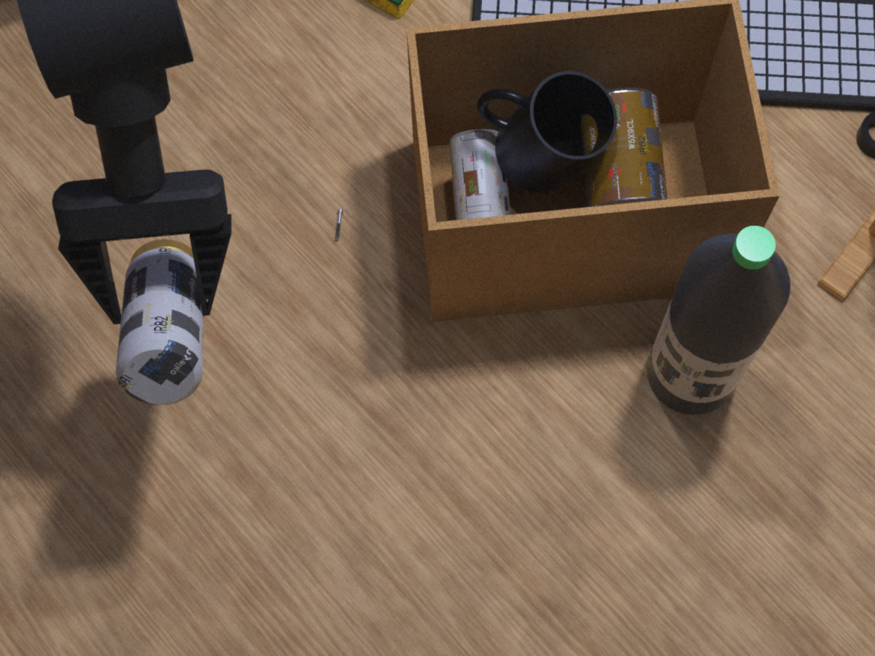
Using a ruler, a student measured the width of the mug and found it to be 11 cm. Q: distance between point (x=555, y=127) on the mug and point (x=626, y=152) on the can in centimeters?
12.4
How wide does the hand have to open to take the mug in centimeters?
11
